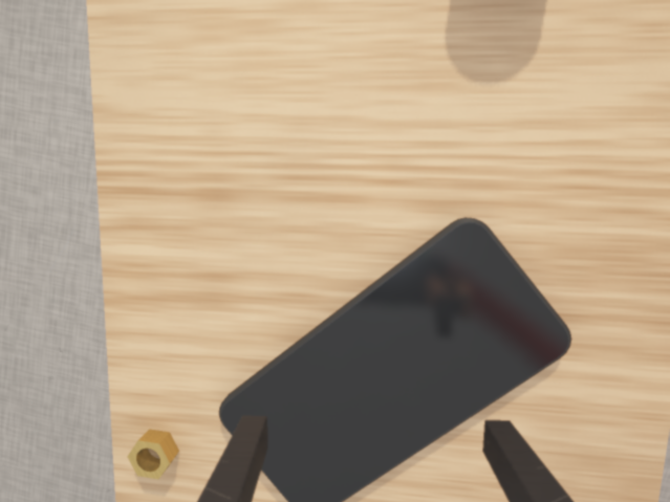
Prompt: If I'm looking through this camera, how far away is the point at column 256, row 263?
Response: Around 190 millimetres

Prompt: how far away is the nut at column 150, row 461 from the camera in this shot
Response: Around 207 millimetres

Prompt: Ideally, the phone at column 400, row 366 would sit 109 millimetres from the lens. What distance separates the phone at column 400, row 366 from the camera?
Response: Around 181 millimetres

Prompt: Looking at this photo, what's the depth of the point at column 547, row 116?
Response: Around 168 millimetres

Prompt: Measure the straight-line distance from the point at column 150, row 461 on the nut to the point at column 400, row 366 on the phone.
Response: Around 137 millimetres

